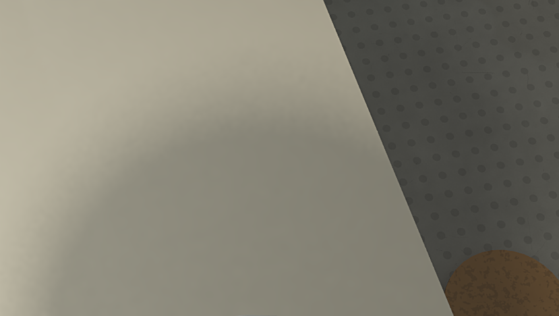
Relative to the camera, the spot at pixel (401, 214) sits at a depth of 9.9 in.
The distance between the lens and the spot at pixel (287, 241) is 9.6 in.
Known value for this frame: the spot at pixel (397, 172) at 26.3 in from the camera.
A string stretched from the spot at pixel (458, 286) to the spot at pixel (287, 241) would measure 16.8 in.
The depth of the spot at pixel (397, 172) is 26.3 in.
